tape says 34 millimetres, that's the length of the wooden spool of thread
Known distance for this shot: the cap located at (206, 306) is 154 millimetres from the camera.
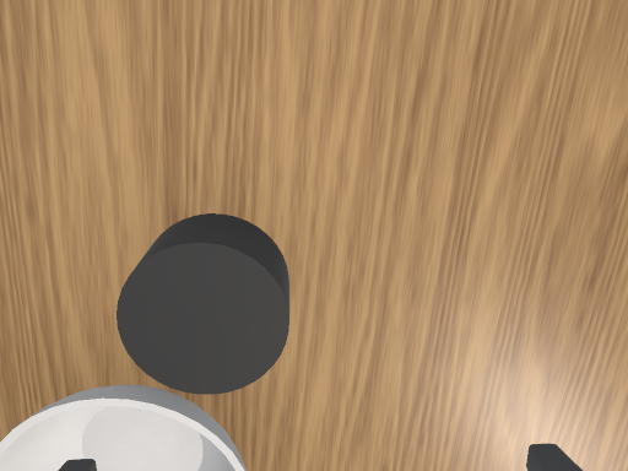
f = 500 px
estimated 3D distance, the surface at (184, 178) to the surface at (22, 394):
109 millimetres
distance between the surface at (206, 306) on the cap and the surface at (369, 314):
66 millimetres
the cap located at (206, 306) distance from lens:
154 millimetres
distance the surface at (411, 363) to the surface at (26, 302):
146 millimetres
